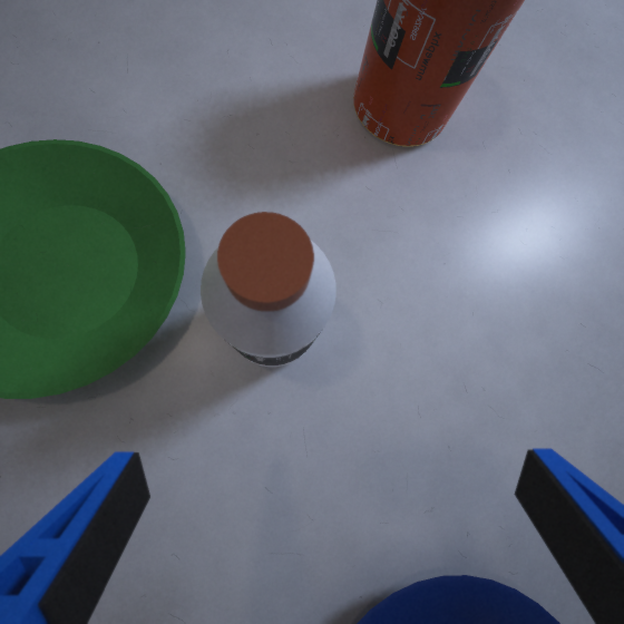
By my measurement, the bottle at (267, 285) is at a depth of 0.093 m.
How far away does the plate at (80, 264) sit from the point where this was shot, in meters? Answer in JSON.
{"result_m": 0.187}
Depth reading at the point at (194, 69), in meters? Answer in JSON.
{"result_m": 0.226}
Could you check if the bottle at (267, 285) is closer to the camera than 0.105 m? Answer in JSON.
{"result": true}
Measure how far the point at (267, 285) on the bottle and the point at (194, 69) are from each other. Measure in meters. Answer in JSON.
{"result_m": 0.214}
